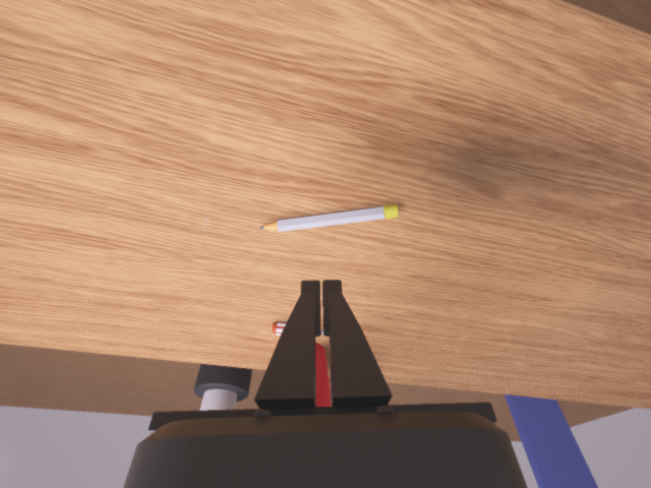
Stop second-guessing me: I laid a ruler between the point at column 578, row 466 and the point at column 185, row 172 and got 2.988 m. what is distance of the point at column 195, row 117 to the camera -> Depth: 0.219 m.
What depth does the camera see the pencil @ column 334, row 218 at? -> Depth: 0.275 m.
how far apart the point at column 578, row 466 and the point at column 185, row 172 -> Straight line: 2.988 m.
